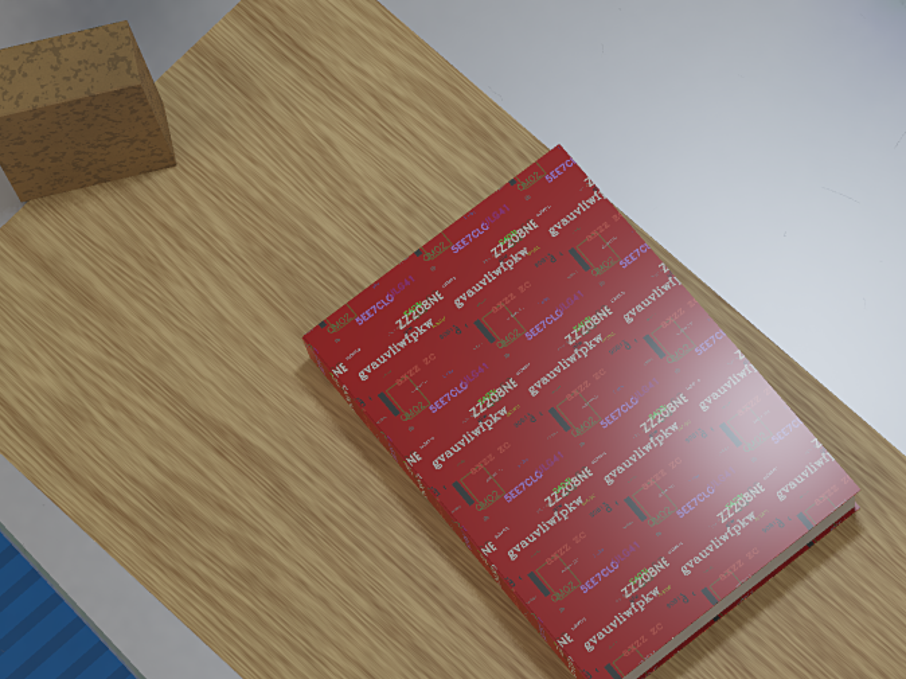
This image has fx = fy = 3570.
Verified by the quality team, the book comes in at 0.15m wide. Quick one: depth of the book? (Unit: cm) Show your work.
Real span = 15.0 cm (your figure)
Edges: (452, 529), (708, 316)
Span in the image = √((708 − 452)² + (529 − 316)²) = 333 px
Depth = focal length × real span / span in the image = 3570 × 15.0 / 333 = 160.8 cm
